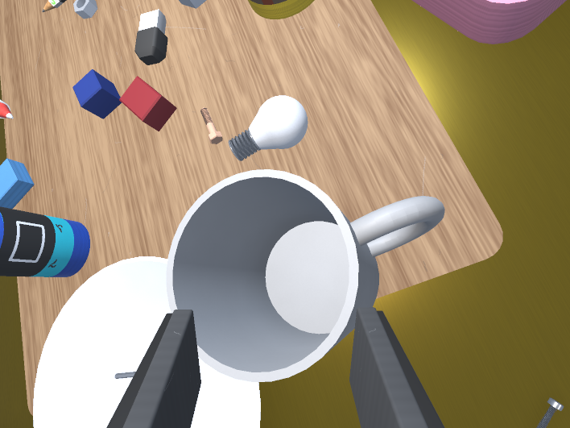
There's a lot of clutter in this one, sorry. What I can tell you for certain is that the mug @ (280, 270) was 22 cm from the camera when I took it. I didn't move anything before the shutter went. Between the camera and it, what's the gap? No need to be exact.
Based on your figure, 22 cm.
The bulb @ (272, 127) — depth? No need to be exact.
21 cm from the camera.
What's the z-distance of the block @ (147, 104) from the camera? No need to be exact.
The camera is 26 cm from the block @ (147, 104).
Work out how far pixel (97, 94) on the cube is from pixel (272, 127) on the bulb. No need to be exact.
I get 18 cm.
